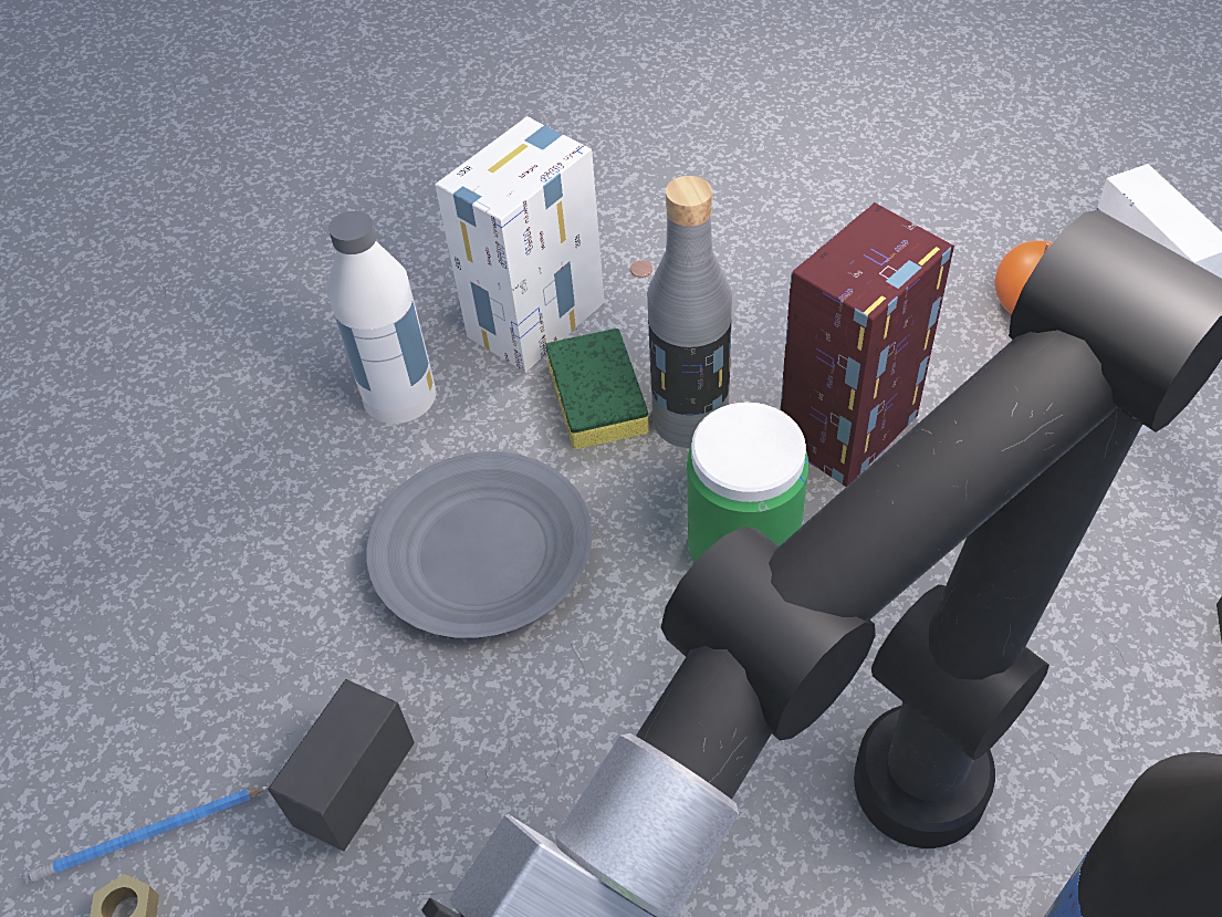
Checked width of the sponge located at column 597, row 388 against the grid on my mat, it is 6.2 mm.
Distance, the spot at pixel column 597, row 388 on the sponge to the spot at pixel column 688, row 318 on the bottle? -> 14.1 cm
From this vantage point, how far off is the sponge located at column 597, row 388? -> 97.1 cm
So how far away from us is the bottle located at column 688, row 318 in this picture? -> 85.8 cm
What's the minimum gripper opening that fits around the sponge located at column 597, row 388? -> That 6.2 mm doesn't fit this picture. I'd estimate 6.2 cm.
